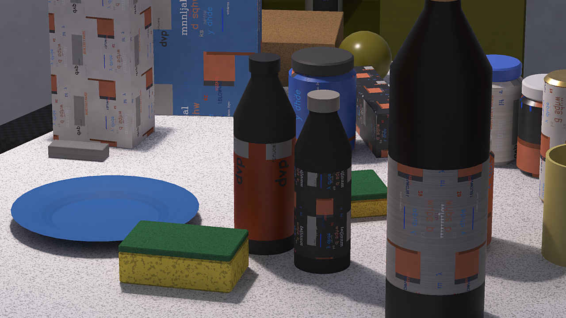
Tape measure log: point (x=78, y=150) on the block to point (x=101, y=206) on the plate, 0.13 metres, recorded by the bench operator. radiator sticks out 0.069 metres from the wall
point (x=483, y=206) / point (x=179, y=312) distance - 0.24 metres
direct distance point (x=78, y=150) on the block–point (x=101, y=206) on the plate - 0.13 metres
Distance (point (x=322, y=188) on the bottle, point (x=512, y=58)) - 0.33 metres
